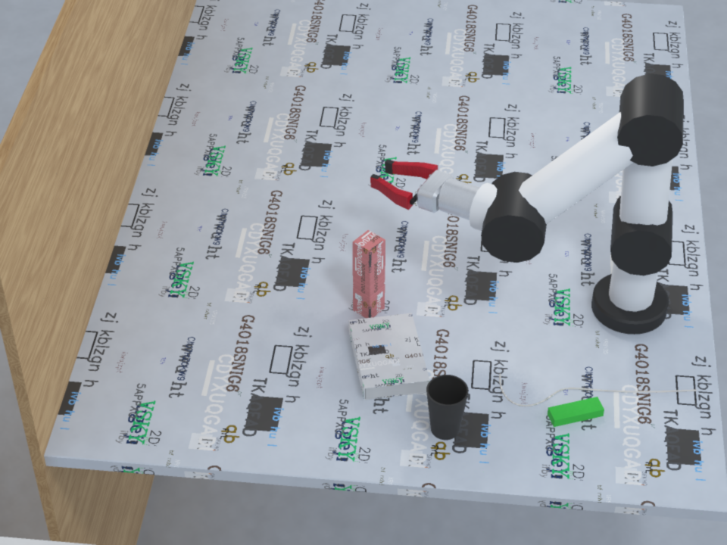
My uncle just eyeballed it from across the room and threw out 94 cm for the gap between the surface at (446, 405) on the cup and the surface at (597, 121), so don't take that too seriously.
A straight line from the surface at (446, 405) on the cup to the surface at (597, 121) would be 100 cm long.
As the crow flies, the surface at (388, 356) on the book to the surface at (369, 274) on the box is 16 cm.
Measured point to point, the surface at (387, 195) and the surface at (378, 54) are 86 cm apart.
